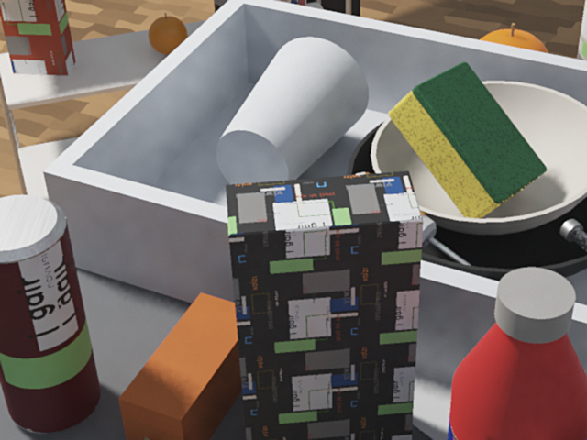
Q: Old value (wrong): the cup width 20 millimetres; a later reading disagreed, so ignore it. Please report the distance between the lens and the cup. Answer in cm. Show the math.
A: Actual size ≈ 6.7 cm
Edges: (256, 85), (323, 152)
Size in the image = √((323 − 256)² + (152 − 85)²) = 95 px
Focal length ≈ 1110 px
Distance from the camera = focal length × actual size ÷ size in the image = 1110 × 6.7 ÷ 95 = 78.3 cm
